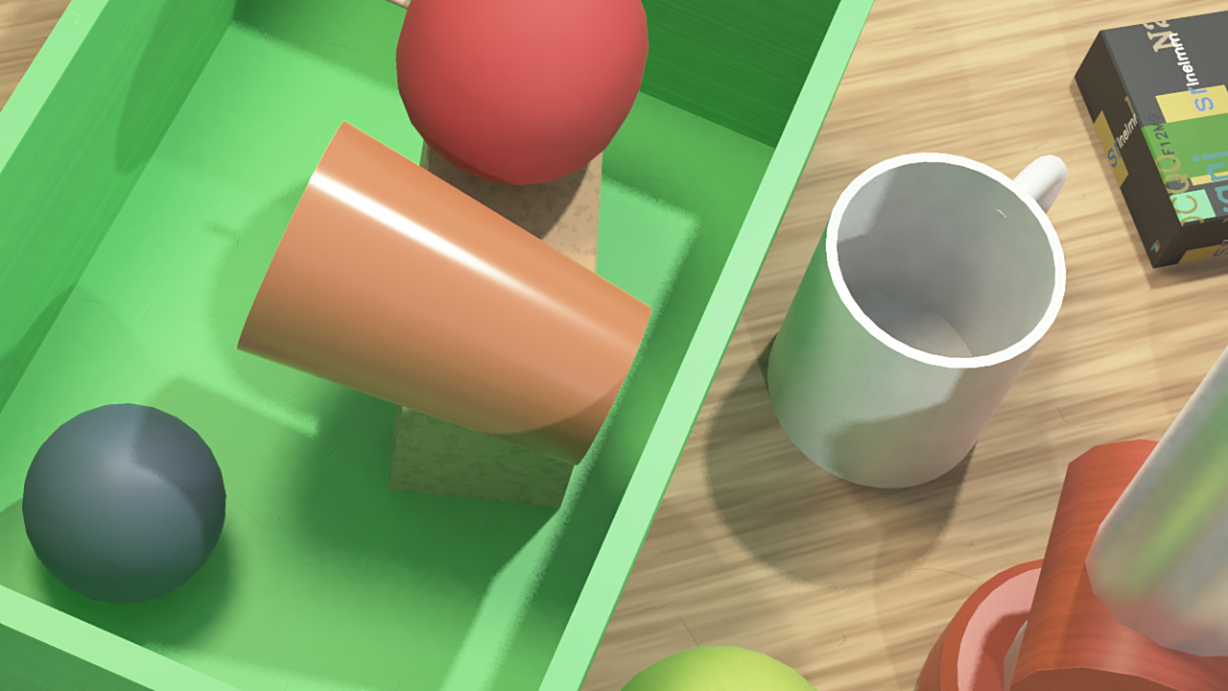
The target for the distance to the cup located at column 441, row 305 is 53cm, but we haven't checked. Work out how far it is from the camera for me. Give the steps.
Real size ≈ 9.7 cm
Edges: (285, 232), (618, 389)
Size in the image = sqrt((618 - 285)^2 + (389 - 232)^2) = 368 px
Focal length ≈ 2560 px
Distance = focal length * real size / size in the image = 2560 * 9.7 / 368 = 67.5 cm
